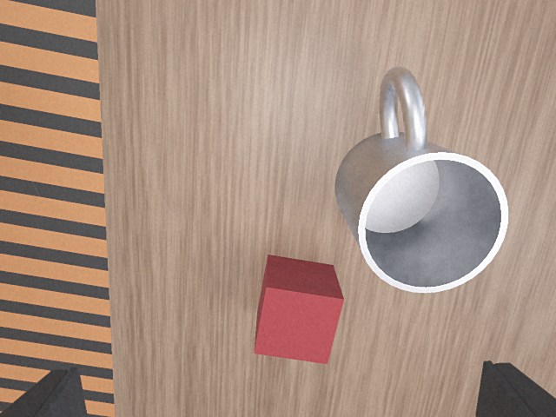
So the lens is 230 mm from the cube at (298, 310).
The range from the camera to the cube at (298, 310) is 230 mm.
